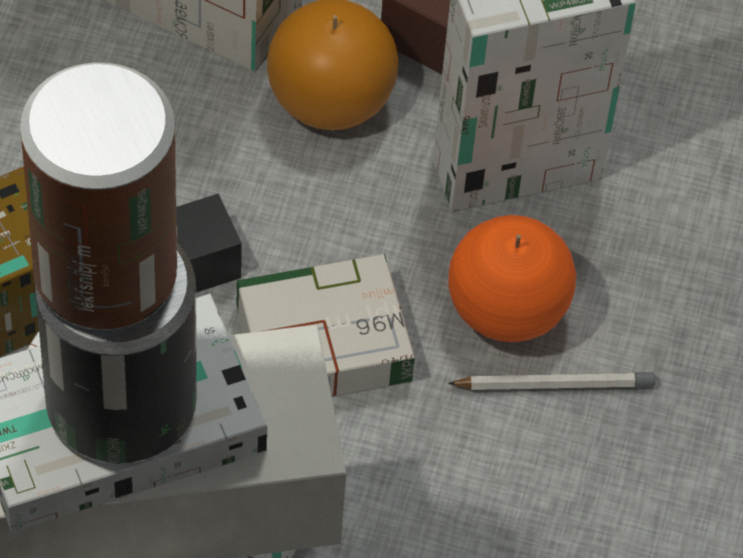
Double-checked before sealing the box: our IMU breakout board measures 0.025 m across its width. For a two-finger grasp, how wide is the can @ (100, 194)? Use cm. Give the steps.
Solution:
Depth ≈ 133.0 cm
Endpoints: (28, 203), (176, 189)
Size in pixels = √((176 − 28)² + (203 − 189)²) = 149 px
Focal length ≈ 3070 px
True size = depth × size in pixels / focal length = 133.0 × 149 / 3070 = 6.5 cm
